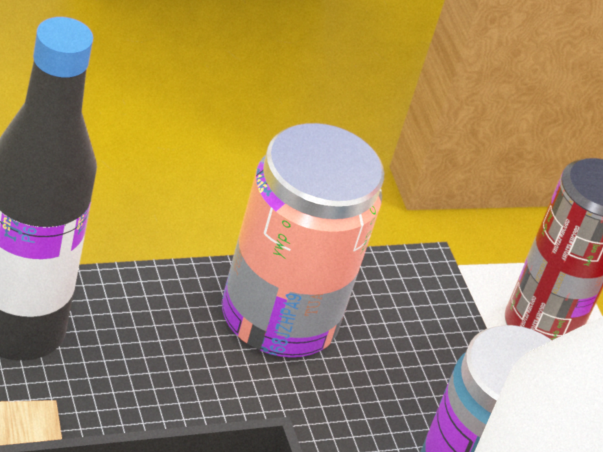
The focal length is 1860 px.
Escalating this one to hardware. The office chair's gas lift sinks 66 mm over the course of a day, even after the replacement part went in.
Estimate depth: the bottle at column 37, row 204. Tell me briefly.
Roughly 1039 mm.
